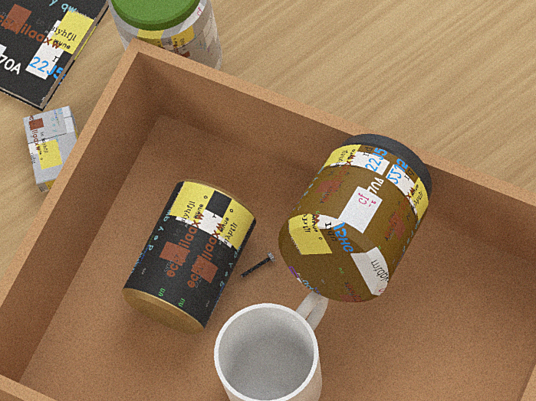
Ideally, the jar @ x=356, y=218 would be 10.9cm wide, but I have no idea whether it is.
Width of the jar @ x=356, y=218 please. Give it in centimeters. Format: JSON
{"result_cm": 8.6}
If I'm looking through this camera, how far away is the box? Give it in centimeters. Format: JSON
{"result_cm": 110.6}
